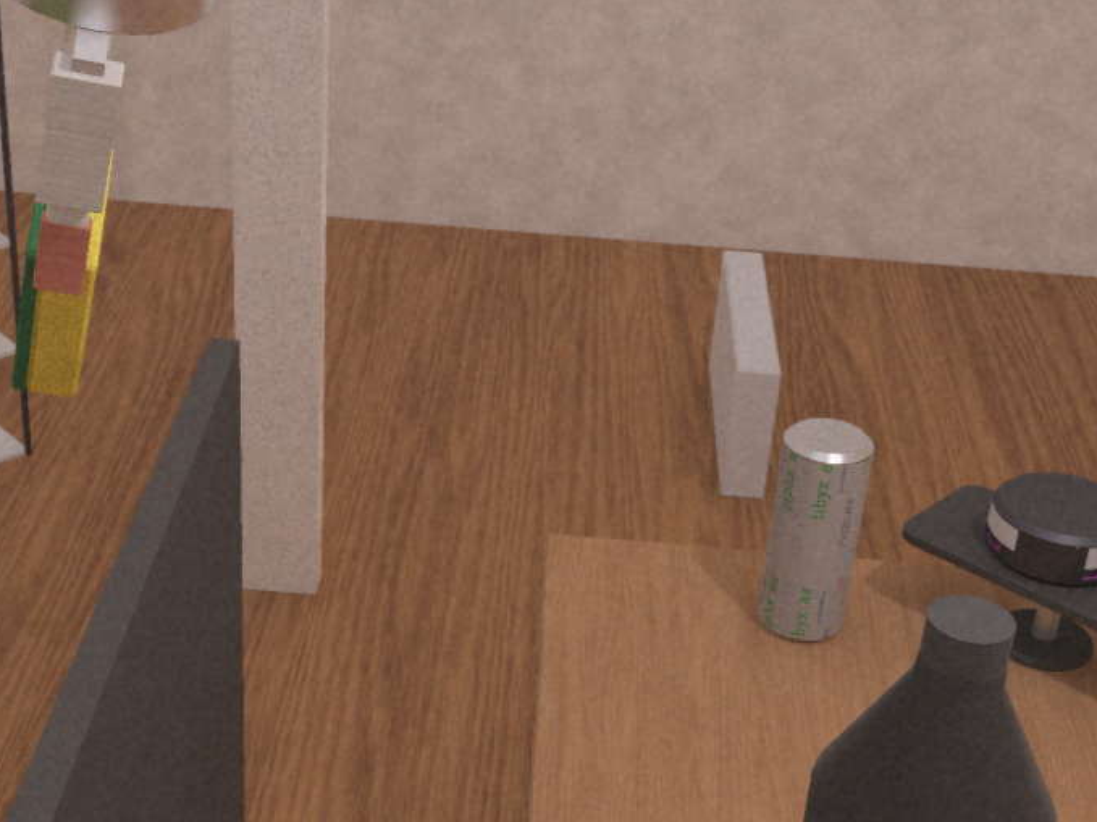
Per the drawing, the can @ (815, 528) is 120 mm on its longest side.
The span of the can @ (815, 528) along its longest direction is 120 mm.
